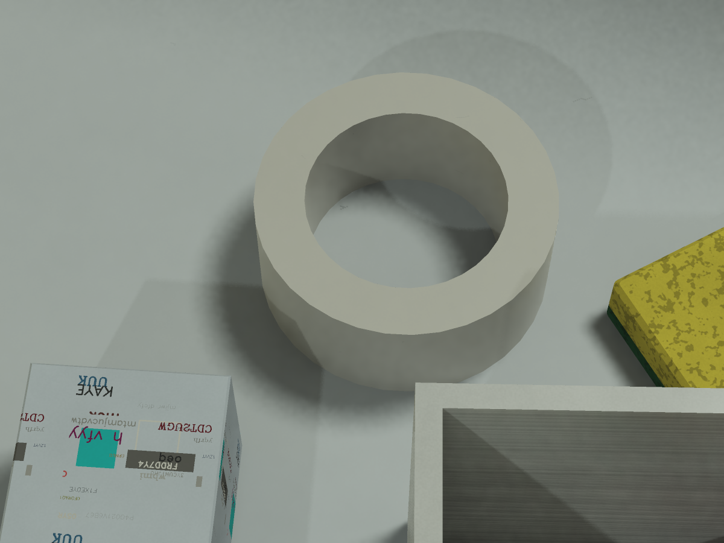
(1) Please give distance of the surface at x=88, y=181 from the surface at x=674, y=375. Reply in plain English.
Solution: My estimate is 0.248 m.
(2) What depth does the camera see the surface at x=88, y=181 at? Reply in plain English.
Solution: 0.713 m.
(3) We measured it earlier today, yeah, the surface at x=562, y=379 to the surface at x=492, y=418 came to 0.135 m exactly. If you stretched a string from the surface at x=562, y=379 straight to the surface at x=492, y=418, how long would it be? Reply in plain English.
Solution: It's 0.135 m, as stated.
